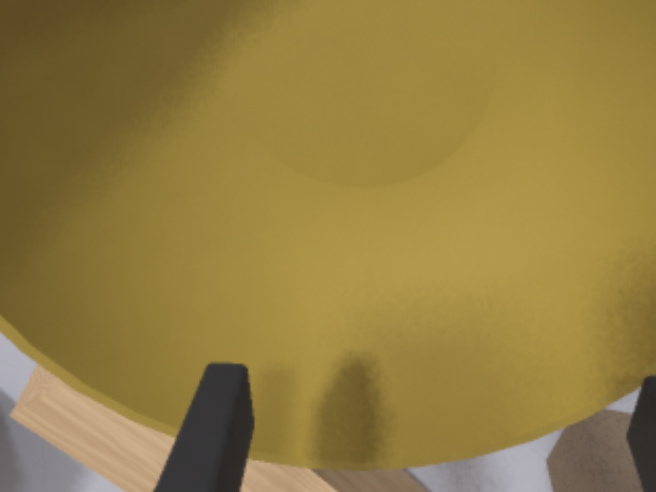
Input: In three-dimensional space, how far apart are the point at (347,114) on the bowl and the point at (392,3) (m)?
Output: 0.027
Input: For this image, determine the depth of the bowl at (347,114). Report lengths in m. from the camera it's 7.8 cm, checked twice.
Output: 0.078
